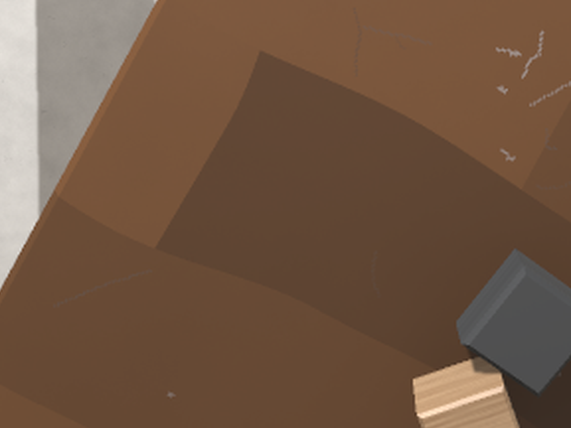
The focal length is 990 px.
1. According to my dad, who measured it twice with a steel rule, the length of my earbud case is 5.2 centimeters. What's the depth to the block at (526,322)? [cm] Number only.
22.7
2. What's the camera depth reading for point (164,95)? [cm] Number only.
23.6
